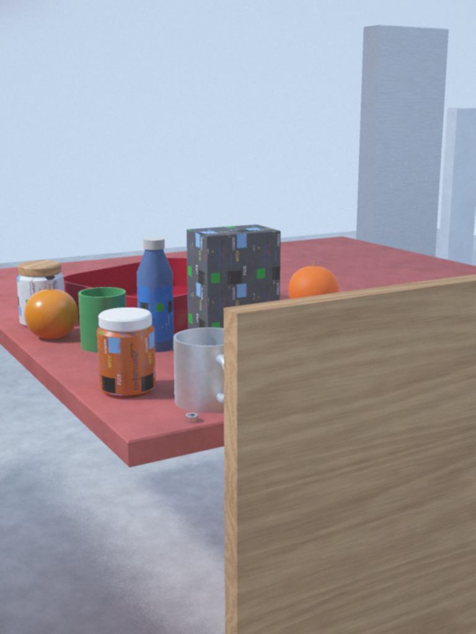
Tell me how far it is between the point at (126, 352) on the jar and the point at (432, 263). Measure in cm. Approximately 102.6 cm.
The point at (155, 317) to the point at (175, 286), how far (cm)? Approximately 42.4 cm.
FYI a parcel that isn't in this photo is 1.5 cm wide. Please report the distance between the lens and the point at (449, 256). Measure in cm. Approximately 280.2 cm.
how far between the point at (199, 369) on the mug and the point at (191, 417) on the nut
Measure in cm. Approximately 5.5 cm.
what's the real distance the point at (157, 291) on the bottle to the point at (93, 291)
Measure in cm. Approximately 11.2 cm.
